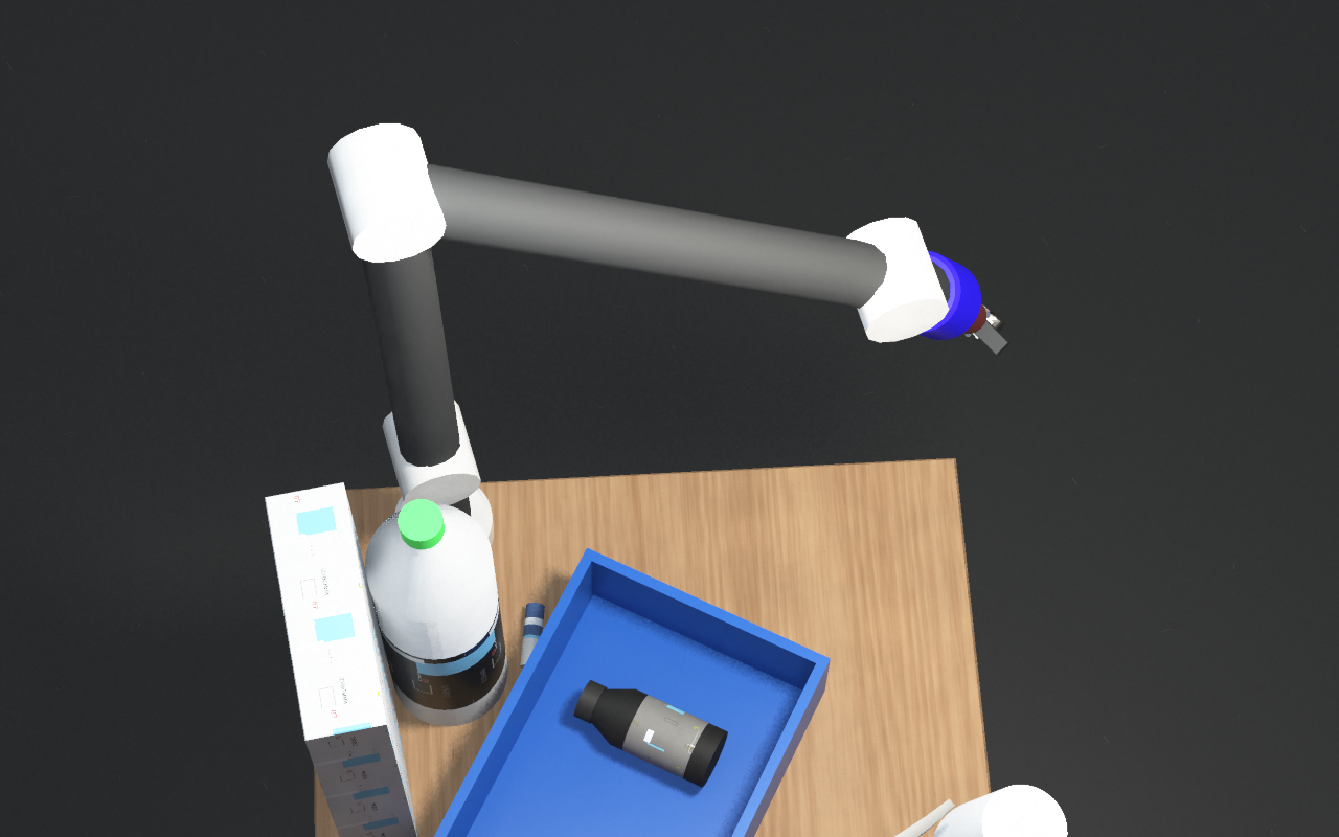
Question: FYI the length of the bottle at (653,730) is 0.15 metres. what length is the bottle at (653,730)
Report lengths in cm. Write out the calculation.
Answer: Real size ≈ 15.0 cm (as stated)
So the length is 15.0 cm.
